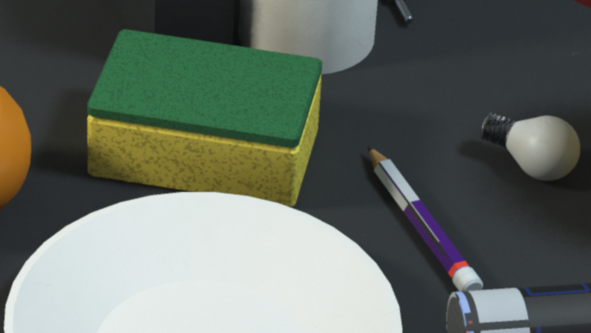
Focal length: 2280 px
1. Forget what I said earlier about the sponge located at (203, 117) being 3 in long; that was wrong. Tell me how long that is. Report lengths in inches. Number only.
4
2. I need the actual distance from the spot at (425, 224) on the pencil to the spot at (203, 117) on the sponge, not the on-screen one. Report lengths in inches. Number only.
4
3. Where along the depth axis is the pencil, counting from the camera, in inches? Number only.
35
